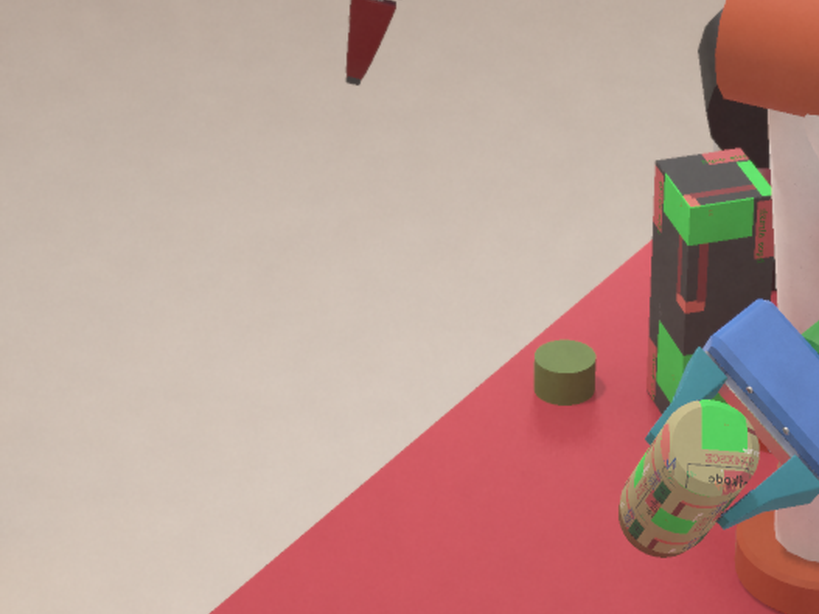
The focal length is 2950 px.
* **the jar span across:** 0.06 m.
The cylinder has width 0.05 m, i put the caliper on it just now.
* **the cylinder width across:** 0.05 m.
